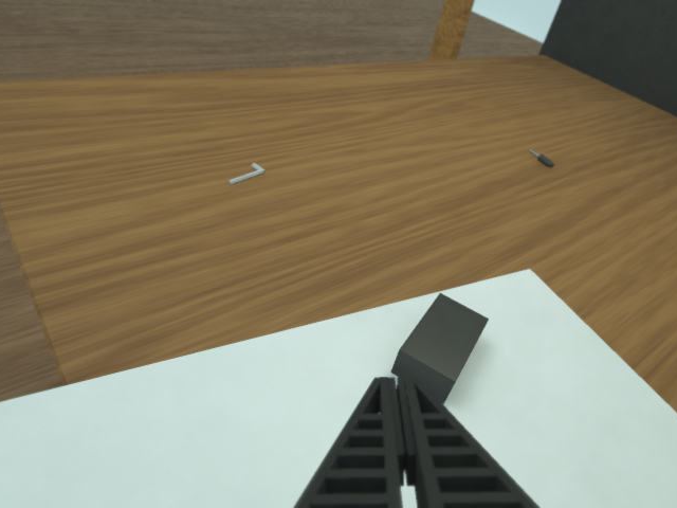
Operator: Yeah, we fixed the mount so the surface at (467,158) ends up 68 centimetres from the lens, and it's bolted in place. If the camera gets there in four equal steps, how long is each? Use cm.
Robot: 17cm.
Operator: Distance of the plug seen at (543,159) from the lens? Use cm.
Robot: 70.4cm.
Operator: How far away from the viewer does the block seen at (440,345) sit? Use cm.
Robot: 35.5cm.
